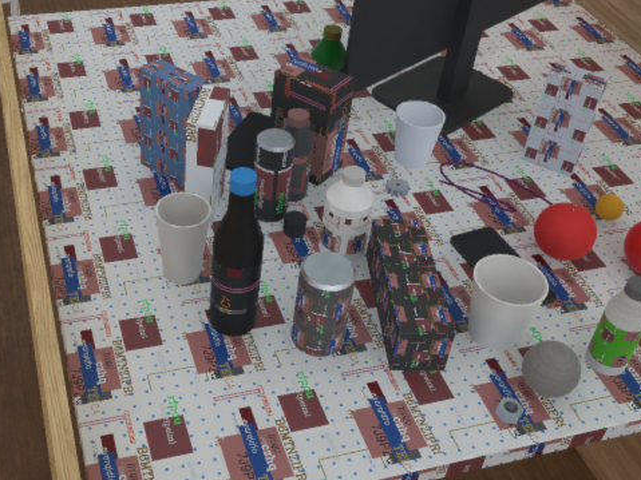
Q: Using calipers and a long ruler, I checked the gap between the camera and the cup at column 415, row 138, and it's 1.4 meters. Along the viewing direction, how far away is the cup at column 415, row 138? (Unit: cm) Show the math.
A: Depth ≈ 140.0 cm, as given
So the depth is 140.0 cm.
